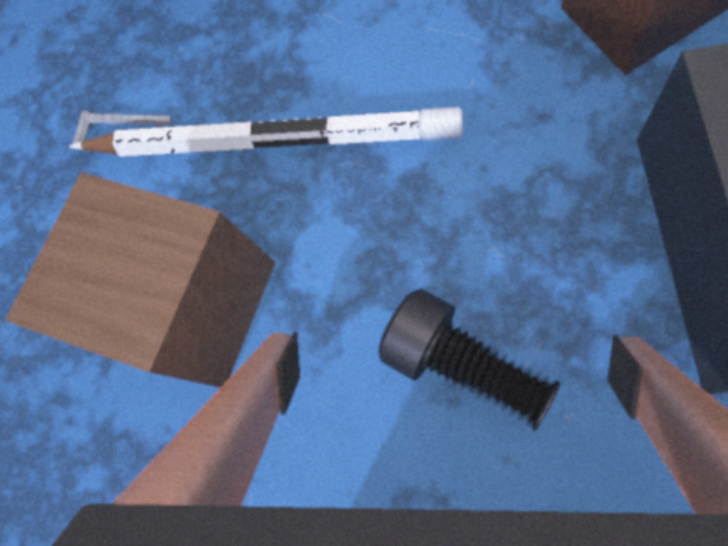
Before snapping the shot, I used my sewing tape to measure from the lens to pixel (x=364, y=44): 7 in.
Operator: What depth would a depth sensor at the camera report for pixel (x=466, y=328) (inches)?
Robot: 5.8 in
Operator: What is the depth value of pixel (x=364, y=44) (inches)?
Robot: 7 in
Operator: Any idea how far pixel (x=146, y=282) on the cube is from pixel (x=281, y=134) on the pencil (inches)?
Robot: 2.4 in
